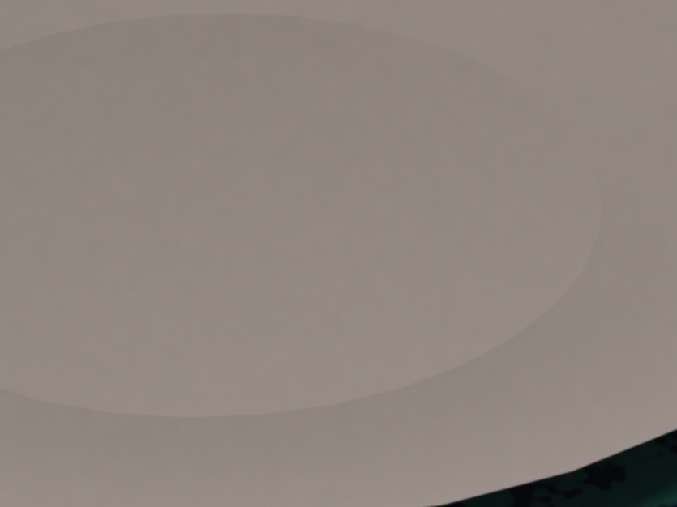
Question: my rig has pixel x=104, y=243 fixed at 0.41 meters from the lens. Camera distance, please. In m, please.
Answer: 0.41 meters

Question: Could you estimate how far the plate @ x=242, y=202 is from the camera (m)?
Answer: 0.418 meters

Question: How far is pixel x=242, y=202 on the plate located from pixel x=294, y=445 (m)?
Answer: 0.062 meters

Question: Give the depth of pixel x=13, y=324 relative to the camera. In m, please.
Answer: 0.394 meters

